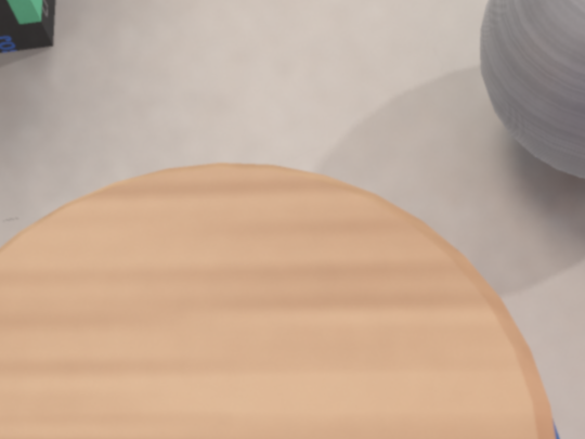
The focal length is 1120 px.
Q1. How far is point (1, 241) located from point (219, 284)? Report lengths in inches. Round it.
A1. 8 inches.

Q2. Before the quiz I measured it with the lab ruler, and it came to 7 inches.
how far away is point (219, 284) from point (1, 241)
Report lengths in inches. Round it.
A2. 7 inches.

